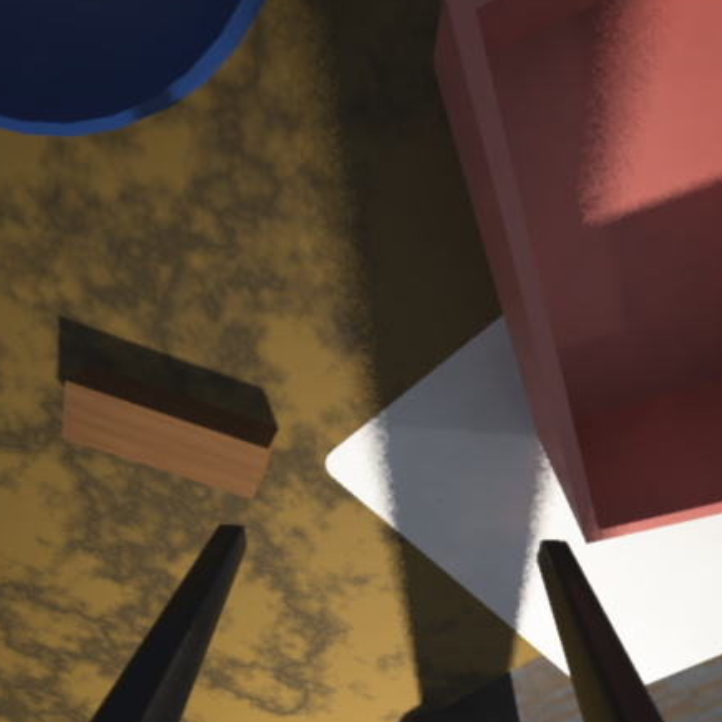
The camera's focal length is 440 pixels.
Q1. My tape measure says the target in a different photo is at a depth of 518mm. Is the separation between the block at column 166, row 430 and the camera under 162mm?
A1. No.

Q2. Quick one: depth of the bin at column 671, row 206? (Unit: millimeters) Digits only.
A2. 153

